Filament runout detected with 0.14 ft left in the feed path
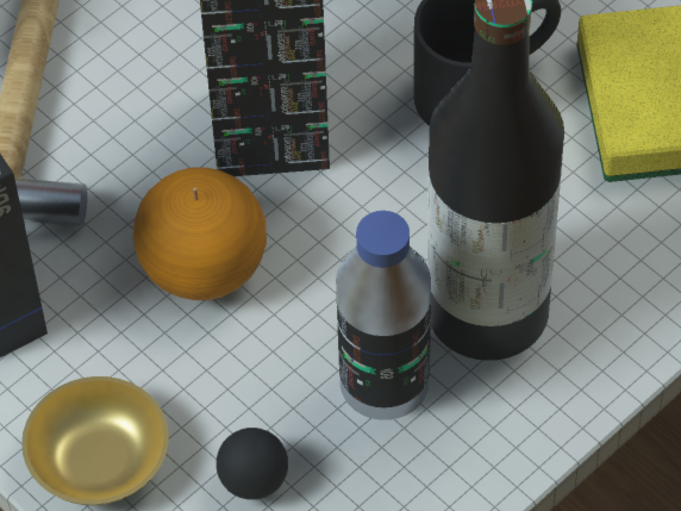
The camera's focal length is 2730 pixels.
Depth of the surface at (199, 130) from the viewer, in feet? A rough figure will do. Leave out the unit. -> 6
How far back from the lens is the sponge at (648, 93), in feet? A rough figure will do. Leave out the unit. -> 6
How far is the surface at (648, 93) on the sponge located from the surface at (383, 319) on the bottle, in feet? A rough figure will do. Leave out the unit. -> 1
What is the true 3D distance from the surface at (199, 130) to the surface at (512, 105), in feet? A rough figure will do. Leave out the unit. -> 1
